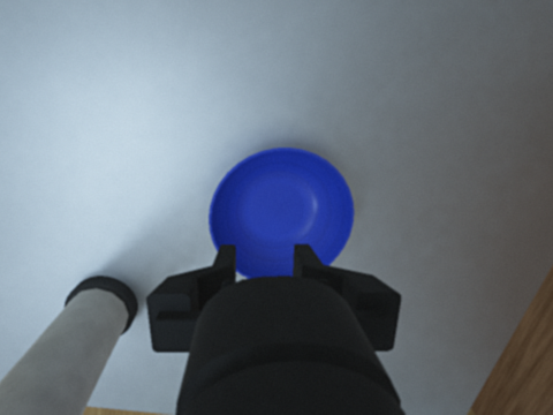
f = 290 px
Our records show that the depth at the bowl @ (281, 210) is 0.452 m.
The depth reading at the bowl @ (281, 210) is 0.452 m.
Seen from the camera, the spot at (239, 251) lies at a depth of 0.436 m.
